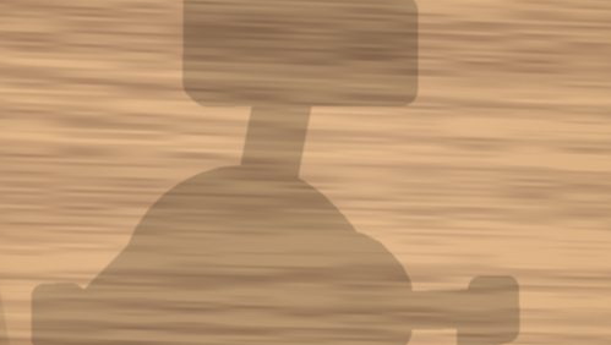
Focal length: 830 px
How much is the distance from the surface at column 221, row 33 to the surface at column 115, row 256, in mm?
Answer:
Approximately 68 millimetres.
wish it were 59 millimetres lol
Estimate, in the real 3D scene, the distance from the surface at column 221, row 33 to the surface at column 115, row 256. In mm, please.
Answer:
About 68 millimetres, straight-line.
